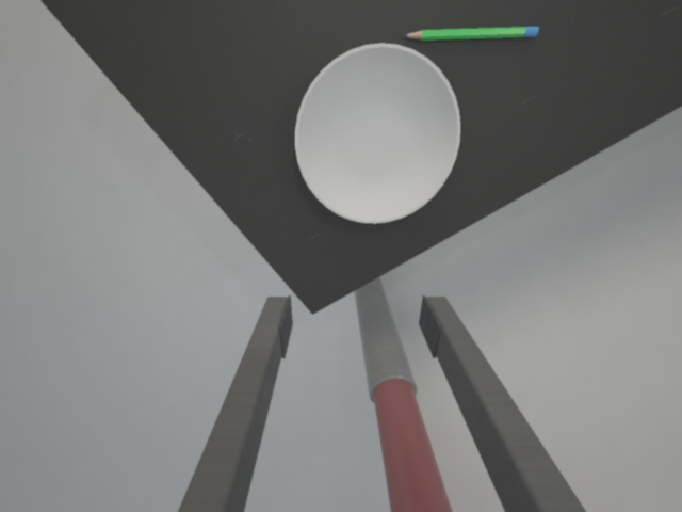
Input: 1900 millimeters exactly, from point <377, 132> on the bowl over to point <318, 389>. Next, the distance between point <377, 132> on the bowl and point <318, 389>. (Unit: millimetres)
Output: 1900 millimeters
